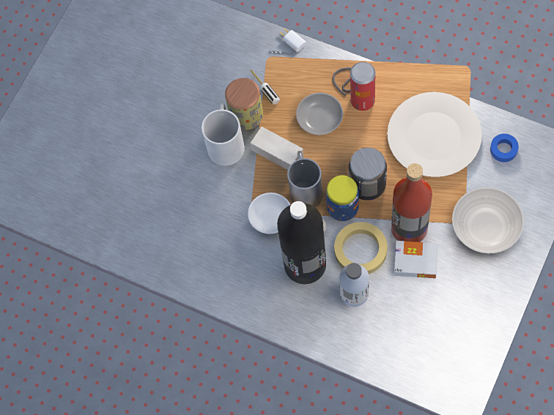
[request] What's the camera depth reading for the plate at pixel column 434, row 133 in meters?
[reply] 2.74
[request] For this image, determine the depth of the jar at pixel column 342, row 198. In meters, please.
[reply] 2.6
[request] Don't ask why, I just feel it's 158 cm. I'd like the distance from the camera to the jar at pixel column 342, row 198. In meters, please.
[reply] 2.6
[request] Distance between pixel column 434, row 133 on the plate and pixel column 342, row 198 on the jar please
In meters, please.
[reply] 0.29
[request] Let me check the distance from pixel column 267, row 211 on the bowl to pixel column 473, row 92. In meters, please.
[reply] 1.24
